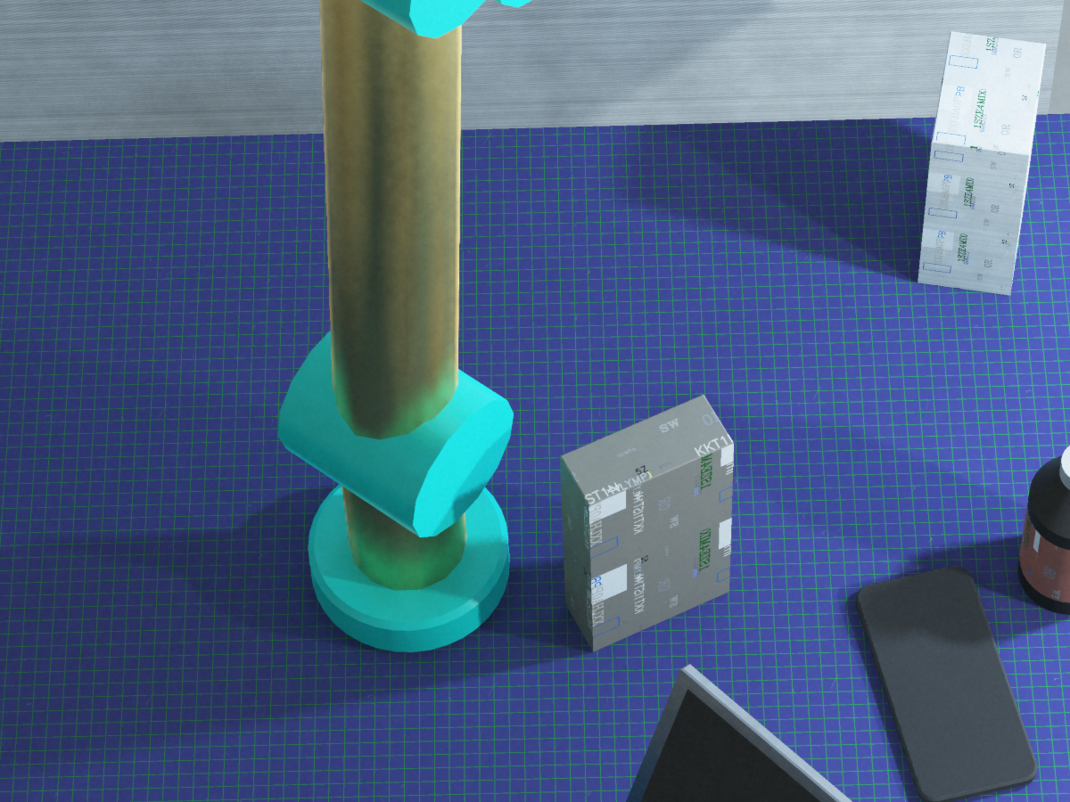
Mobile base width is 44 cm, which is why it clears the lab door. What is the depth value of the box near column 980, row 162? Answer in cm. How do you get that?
True span: about 6.2 cm
Edges: (930, 156), (1028, 169)
Span in the image = sqrt((1028 - 930)^2 + (169 - 156)^2) = 99 px
Focal length: about 3910 px
Distance = focal length * true span / span in the image = 3910 * 6.2 / 99 = 244.9 cm
